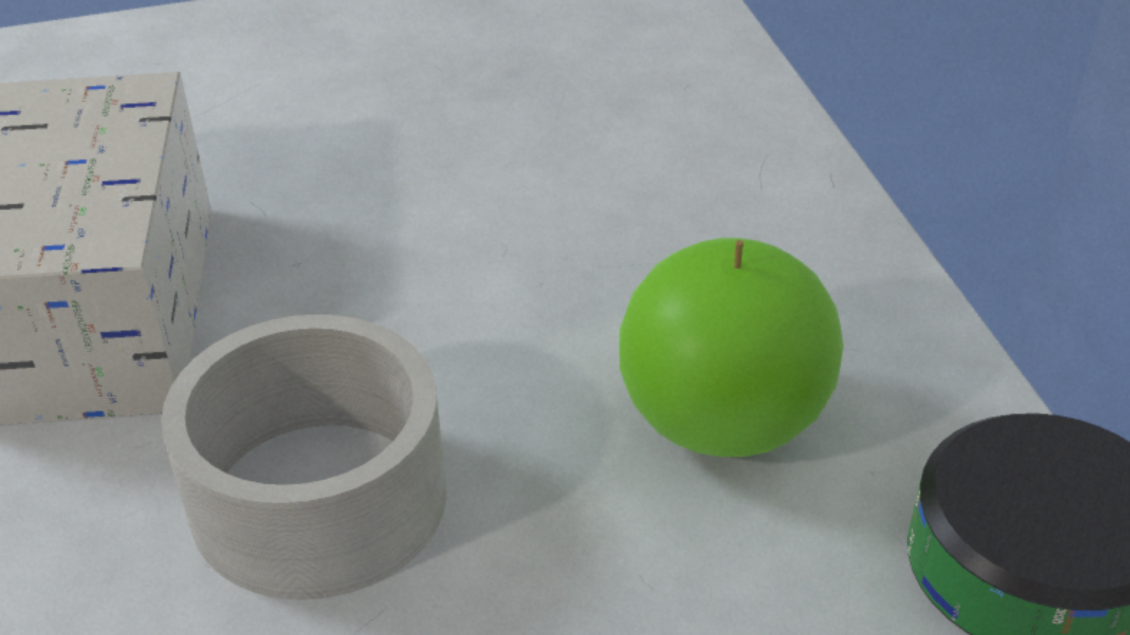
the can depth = 45 centimeters
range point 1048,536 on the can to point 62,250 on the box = 35 centimeters
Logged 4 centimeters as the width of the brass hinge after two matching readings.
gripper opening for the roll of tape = 9 centimeters
